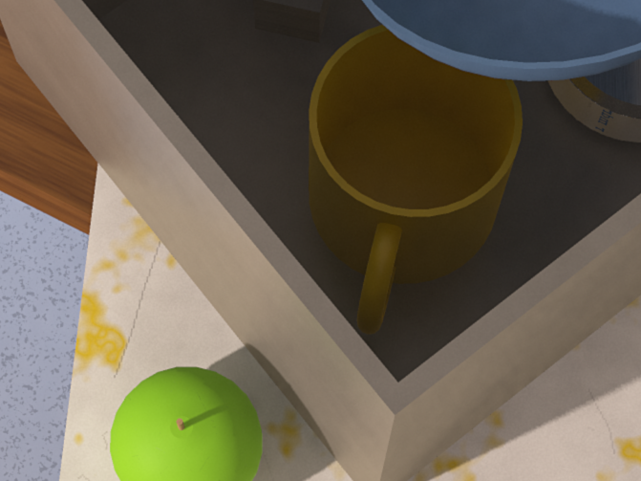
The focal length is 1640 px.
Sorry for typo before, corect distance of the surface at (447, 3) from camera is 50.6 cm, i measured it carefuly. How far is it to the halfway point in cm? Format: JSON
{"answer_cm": 25.3}

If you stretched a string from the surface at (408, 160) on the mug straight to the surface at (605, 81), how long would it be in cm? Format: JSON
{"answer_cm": 7}

